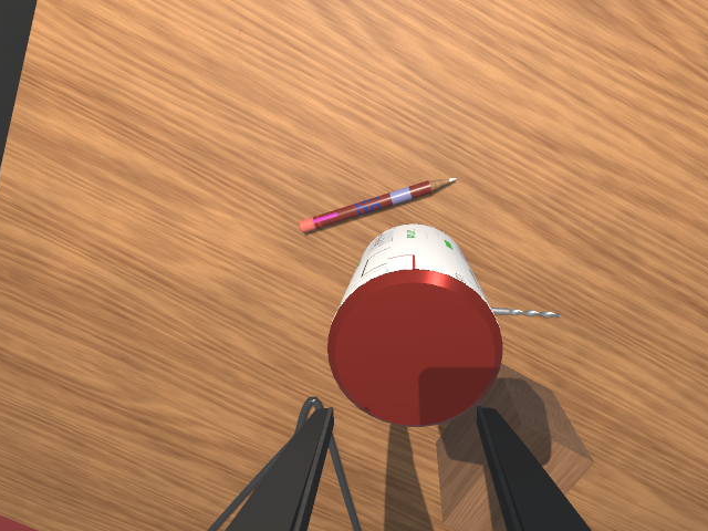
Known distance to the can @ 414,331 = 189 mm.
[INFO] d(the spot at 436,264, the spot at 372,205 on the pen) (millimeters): 114
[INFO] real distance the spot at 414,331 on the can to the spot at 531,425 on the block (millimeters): 135
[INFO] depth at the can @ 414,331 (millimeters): 189
